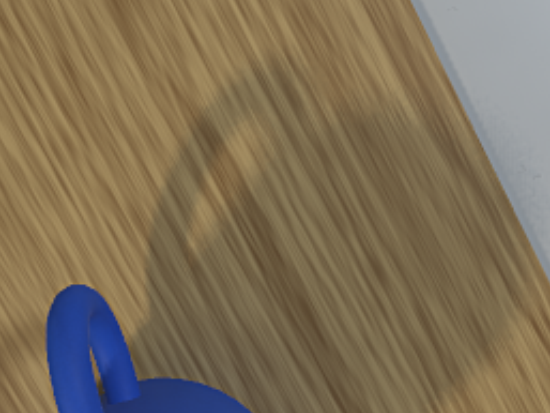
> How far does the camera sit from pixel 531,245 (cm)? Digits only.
25.8
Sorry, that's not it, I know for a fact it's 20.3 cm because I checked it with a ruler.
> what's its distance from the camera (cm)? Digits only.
20.3
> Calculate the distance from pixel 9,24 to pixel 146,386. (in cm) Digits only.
9
